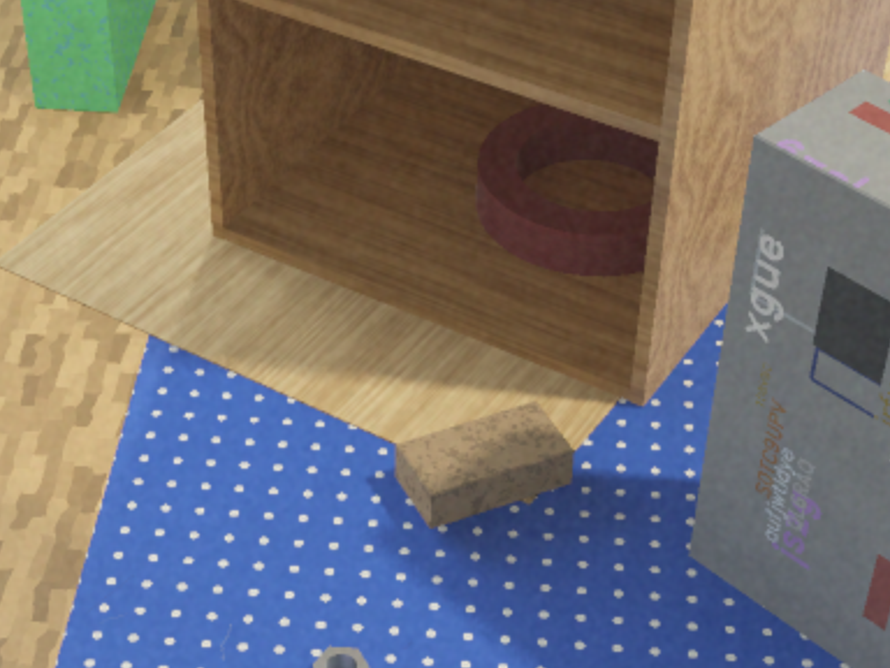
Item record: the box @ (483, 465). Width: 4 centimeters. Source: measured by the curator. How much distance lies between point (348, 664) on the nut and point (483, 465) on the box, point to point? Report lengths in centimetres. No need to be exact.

11 centimeters

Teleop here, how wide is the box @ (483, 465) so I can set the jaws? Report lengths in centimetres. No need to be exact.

4 centimeters

